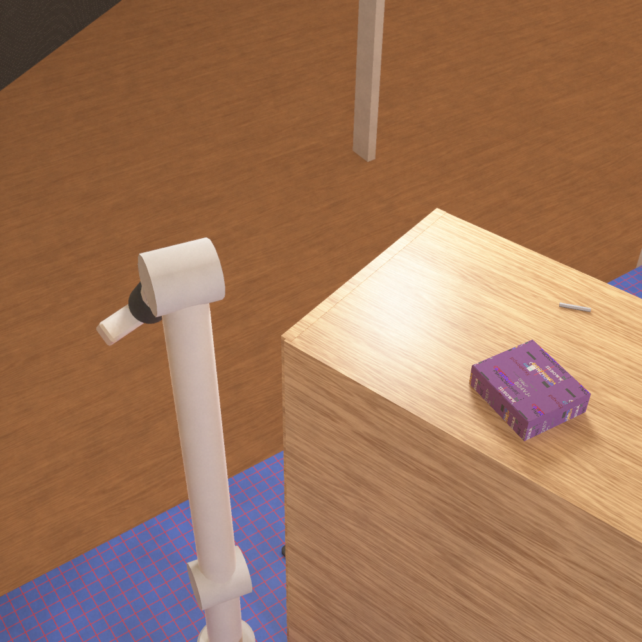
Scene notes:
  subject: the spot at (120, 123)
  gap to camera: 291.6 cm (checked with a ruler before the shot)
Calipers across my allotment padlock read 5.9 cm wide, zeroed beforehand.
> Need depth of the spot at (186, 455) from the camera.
The spot at (186, 455) sits 82.3 cm from the camera.
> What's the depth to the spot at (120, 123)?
The spot at (120, 123) sits 291.6 cm from the camera.
